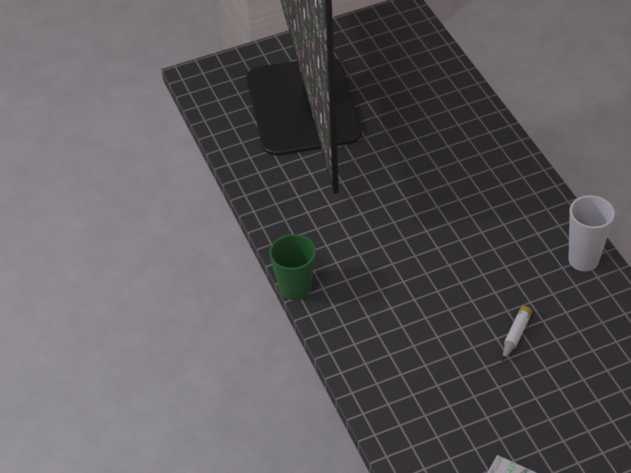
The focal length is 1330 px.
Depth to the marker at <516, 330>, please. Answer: 6.3 ft
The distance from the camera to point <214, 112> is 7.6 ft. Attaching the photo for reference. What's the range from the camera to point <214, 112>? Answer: 7.6 ft
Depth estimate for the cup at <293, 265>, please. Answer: 6.7 ft
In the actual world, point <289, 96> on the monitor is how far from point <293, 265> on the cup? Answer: 1.3 ft
